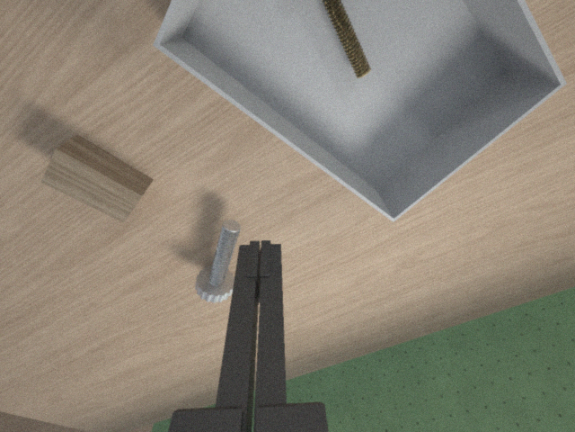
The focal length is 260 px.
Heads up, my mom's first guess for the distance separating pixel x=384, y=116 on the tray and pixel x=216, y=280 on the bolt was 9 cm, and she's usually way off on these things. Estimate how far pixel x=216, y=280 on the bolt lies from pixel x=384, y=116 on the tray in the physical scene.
around 20.3 cm
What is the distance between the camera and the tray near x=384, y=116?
around 19.2 cm
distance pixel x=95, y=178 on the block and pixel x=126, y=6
around 10.7 cm
